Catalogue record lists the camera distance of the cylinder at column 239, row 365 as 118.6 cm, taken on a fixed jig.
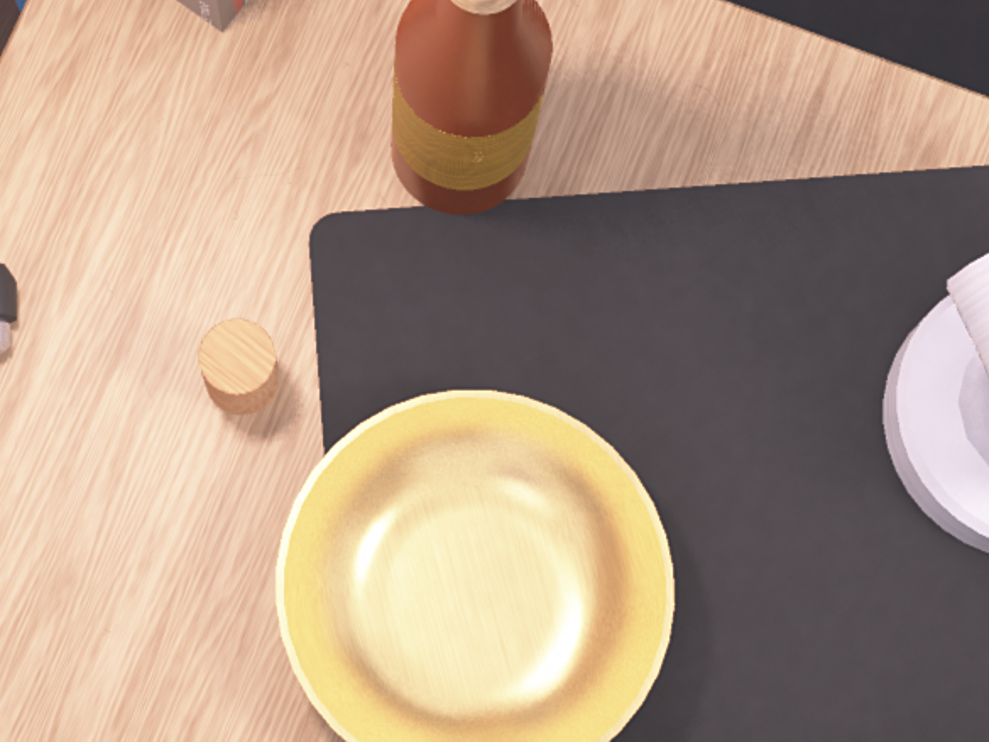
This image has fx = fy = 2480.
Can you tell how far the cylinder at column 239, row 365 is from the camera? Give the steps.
Depth ≈ 118.6 cm (from the question)
No estimate is needed, so the answer is 118.6 cm.
